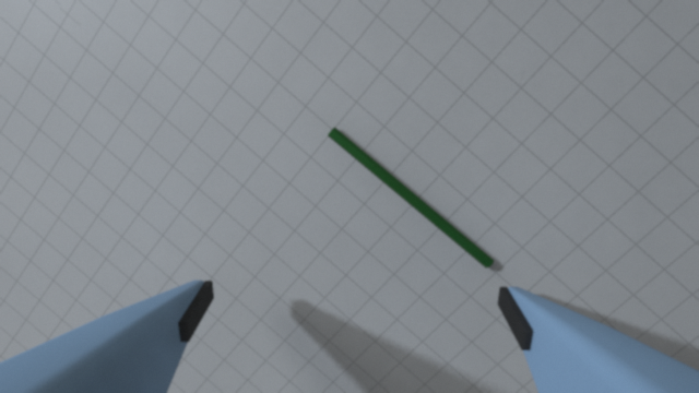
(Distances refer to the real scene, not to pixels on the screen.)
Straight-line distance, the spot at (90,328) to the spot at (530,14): 116 mm.
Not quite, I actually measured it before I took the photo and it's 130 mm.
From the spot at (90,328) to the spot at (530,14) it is 130 mm.
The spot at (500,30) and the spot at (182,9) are 93 mm apart.
